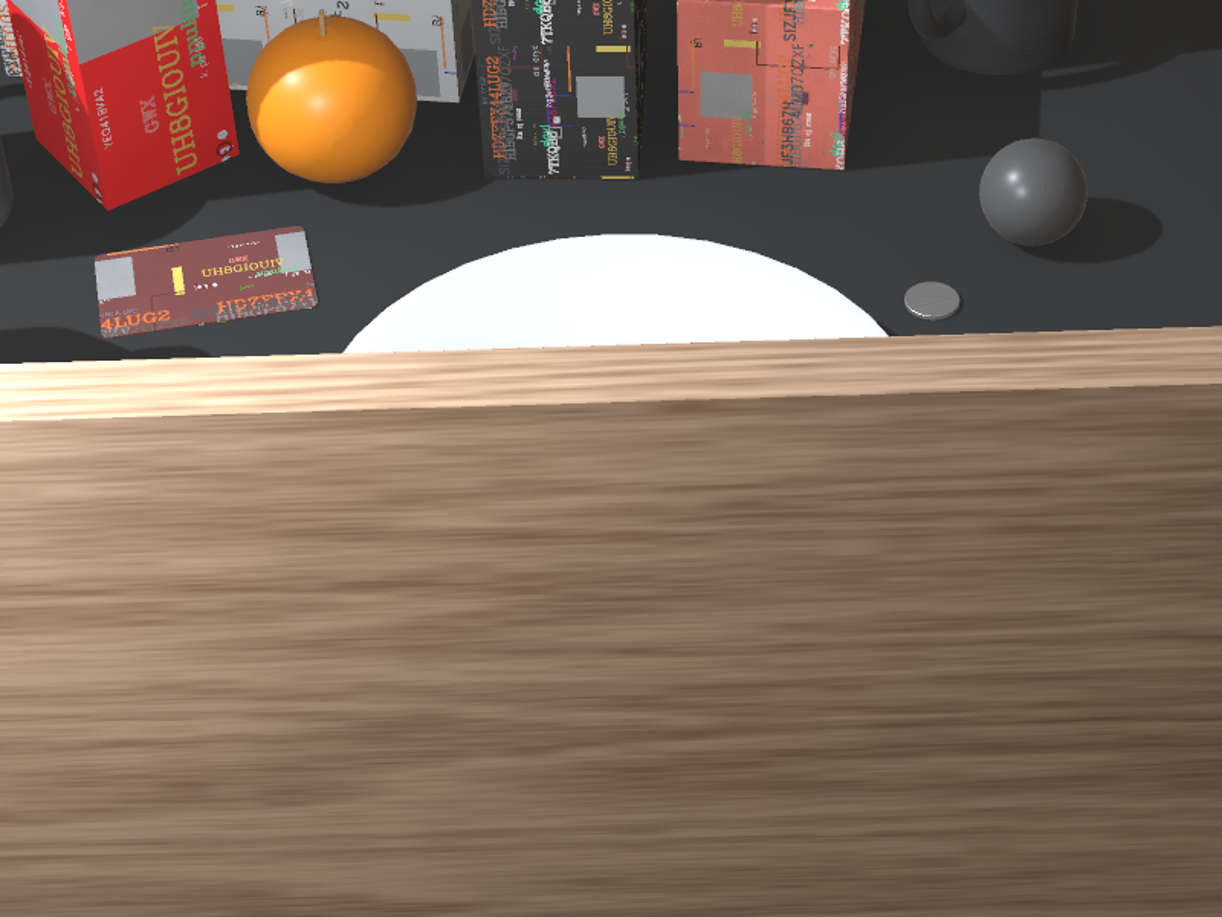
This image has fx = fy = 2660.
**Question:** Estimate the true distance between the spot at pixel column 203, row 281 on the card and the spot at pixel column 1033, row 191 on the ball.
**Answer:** 33.3 cm

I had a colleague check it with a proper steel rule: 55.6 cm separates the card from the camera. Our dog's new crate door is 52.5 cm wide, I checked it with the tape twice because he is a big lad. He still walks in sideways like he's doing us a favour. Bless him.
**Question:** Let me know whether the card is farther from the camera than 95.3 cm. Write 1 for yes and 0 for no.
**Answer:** 0

